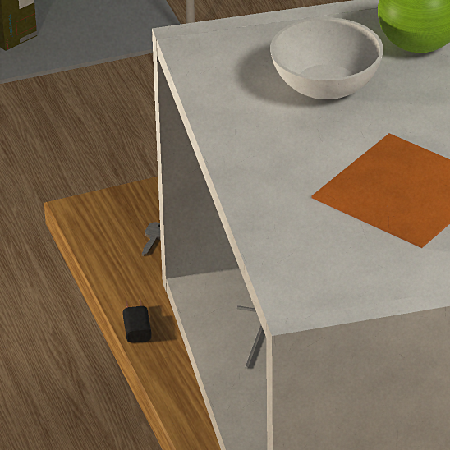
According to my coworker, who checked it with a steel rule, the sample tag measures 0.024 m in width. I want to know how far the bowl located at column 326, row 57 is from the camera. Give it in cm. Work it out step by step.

True span: about 9.3 cm
Edges: (272, 58), (381, 58)
Apparent span = 381 - 272 = 109 px
Focal length: about 2470 px
Depth = focal length * true span / apparent span = 2470 * 9.3 / 109 = 210.7 cm
